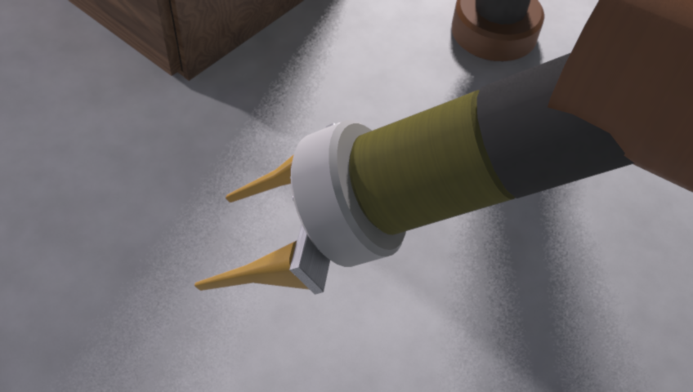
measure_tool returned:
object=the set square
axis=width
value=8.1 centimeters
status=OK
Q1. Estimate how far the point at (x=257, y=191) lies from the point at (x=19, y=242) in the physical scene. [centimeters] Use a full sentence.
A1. A straight line from the point at (x=19, y=242) to the point at (x=257, y=191) would be 27.5 centimeters long.

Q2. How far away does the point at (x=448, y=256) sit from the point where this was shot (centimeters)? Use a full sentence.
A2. The point at (x=448, y=256) sits 60.4 centimeters from the camera.

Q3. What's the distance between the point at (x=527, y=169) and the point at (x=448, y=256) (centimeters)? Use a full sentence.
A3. The Euclidean distance from the point at (x=527, y=169) to the point at (x=448, y=256) measures 30.9 centimeters.

